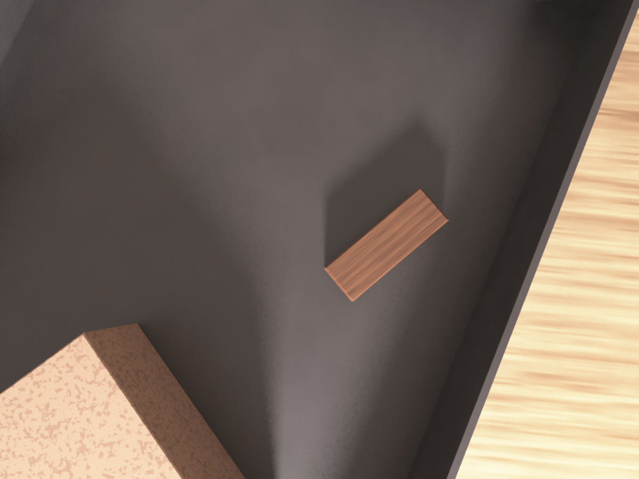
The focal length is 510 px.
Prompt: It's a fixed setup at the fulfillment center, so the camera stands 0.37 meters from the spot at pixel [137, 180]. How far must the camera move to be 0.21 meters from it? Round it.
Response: 0.16 meters

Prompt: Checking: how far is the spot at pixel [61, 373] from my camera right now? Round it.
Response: approximately 0.28 meters

